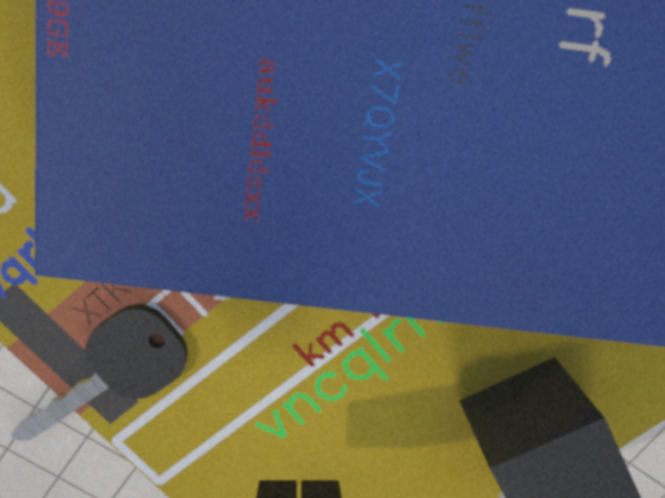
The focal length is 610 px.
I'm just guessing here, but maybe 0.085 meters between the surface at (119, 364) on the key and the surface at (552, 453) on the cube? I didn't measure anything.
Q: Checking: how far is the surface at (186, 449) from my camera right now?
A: 0.16 meters.
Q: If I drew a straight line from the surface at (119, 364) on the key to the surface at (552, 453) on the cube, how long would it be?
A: 0.1 meters.
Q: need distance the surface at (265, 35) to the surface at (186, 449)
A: 0.108 meters.
